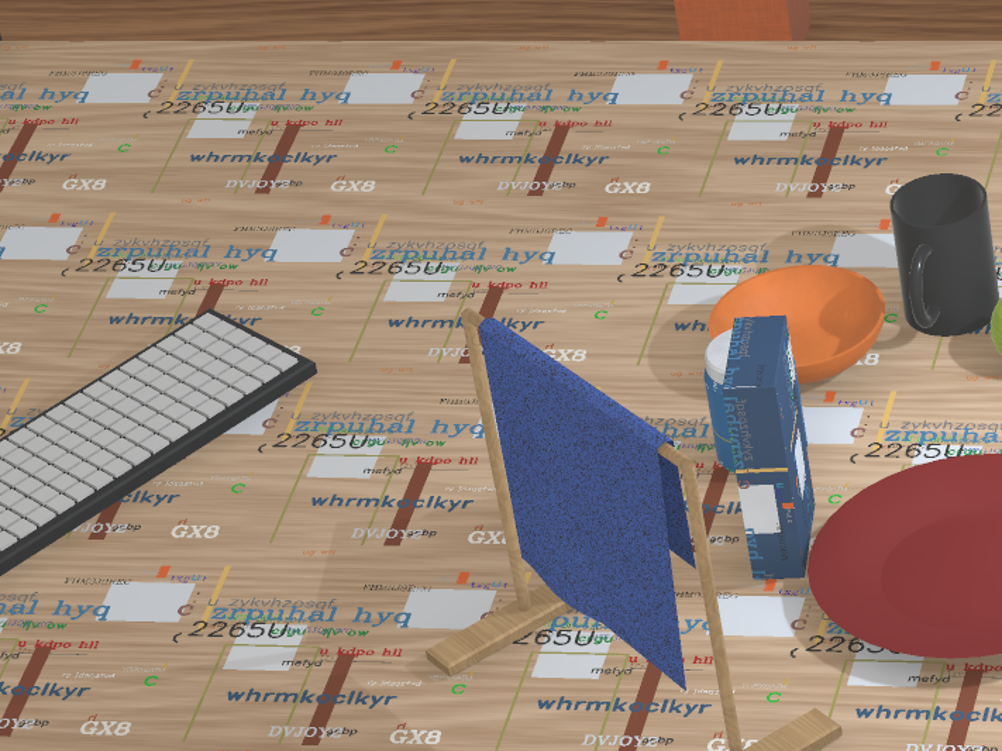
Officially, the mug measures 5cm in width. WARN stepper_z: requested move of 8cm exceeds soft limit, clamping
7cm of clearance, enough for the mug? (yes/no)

yes

